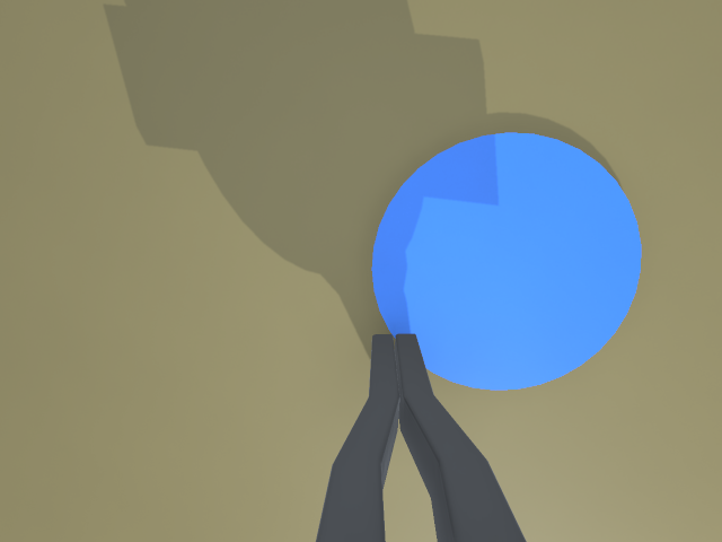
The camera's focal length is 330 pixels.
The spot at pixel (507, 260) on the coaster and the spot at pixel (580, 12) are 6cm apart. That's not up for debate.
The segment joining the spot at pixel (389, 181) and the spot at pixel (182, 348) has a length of 8cm.
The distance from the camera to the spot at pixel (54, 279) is 10cm.
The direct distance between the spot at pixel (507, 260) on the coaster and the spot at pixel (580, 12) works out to 6cm.
